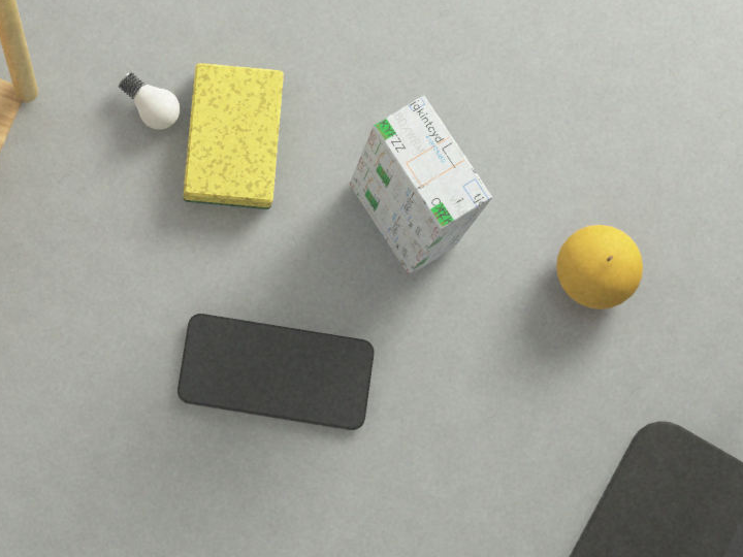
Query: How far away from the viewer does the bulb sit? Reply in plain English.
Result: Seen from the camera, the bulb lies at a depth of 1.46 m.
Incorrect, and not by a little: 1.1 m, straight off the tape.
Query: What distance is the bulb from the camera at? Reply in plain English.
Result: Along the camera's viewing axis, the bulb is 1.1 m out.
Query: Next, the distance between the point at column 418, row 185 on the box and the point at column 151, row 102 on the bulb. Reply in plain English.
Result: The segment joining the point at column 418, row 185 on the box and the point at column 151, row 102 on the bulb has a length of 0.2 m.
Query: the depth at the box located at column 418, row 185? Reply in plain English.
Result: The box located at column 418, row 185 sits 0.97 m from the camera.
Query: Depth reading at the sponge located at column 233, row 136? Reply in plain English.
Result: Relative to the camera, the sponge located at column 233, row 136 sits at a depth of 1.1 m.
